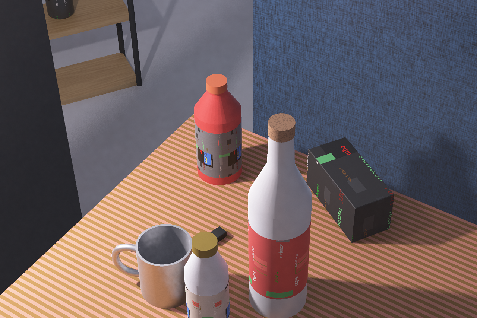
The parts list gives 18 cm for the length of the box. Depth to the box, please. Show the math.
True size: about 18.0 cm (from the question)
Edge pixels: (318, 146), (382, 231)
Apparent size = sqrt((382 - 318)^2 + (231 - 146)^2) = 106 px
Focal length: about 910 px
Distance from the camera = focal length * true size / apparent size = 910 * 18.0 / 106 = 154.5 cm
